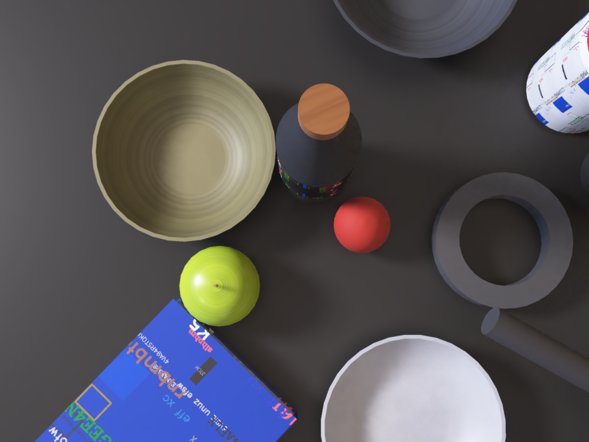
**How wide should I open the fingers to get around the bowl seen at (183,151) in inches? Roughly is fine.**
roughly 6 in

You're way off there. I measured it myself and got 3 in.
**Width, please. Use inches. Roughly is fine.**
3 in

